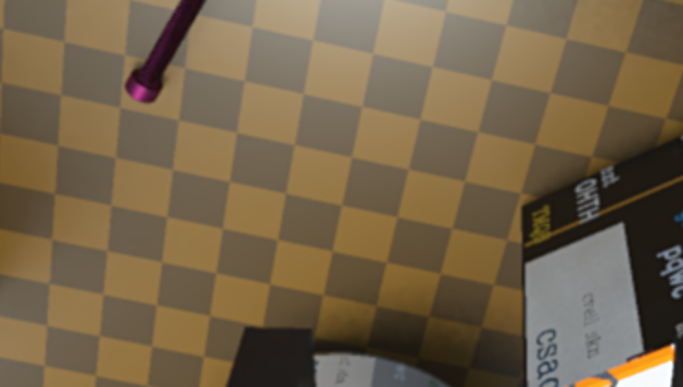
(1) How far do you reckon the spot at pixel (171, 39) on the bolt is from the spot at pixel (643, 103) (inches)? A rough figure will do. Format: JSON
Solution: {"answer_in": 3}
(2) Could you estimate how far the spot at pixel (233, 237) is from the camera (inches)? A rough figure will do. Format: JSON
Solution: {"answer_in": 9}
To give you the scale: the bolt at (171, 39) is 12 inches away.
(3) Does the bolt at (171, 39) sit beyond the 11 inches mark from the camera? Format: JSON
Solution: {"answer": true}
